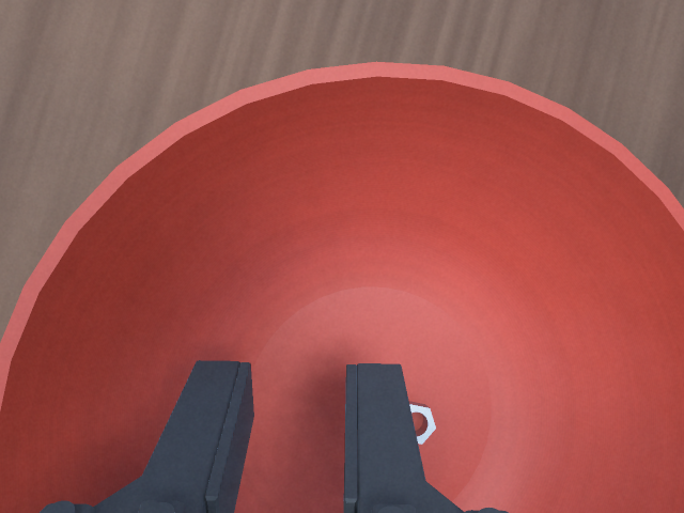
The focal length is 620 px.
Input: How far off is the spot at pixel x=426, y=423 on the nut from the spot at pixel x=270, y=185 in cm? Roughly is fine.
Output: 7 cm
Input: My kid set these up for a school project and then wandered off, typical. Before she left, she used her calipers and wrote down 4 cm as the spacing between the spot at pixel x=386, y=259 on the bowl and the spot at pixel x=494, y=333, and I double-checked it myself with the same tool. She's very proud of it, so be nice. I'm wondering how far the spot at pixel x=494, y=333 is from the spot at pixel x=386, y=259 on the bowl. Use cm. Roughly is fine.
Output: 4 cm
